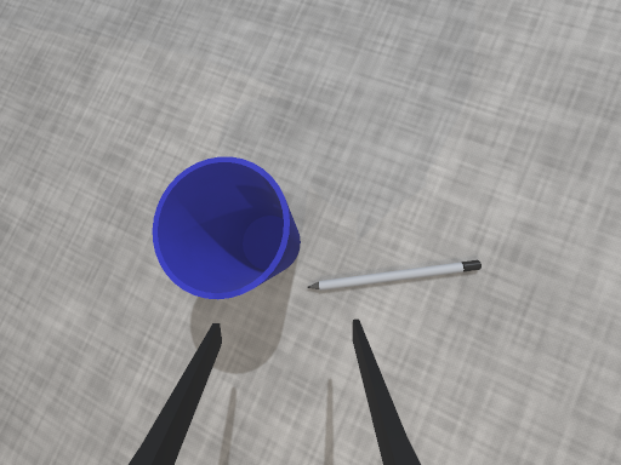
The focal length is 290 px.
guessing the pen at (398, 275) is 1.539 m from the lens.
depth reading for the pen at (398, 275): 0.215 m
